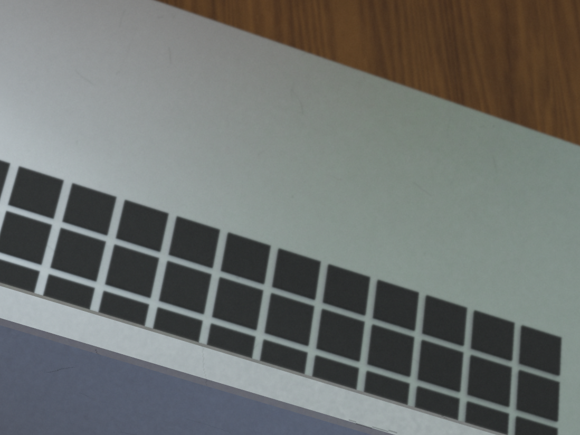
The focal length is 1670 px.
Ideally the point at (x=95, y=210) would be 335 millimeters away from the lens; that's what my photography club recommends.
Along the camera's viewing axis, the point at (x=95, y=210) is 571 millimeters out.
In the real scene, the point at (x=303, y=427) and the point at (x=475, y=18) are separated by 403 millimeters, point to point.
